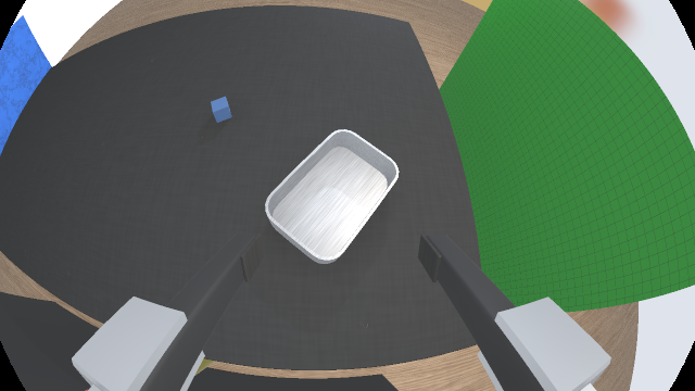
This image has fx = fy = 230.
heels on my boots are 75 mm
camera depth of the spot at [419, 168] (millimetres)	392
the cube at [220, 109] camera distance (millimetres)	339
